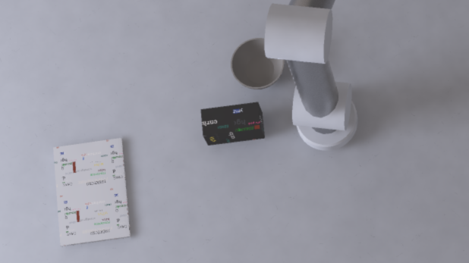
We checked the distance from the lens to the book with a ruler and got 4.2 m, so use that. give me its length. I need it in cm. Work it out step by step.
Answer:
Distance from the camera = 420.0 cm (as stated)
Opposite edges: (87, 142), (95, 241)
Size in pixels = √((95 - 87)² + (241 - 142)²) = 99 px
Focal length ≈ 1730 px
Physical size = distance from the camera · size in pixels / focal length = 420.0 · 99 / 1730 = 24.0 cm
